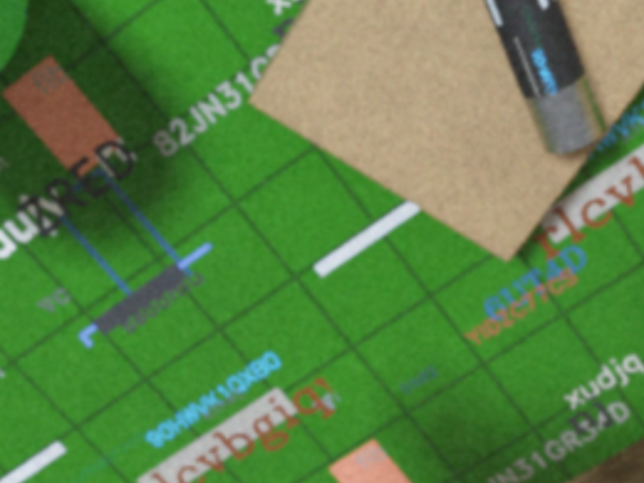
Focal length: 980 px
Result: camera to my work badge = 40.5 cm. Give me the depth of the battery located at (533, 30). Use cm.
Depth: 25.5 cm.

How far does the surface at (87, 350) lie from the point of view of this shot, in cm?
It's roughly 33.8 cm from the lens.

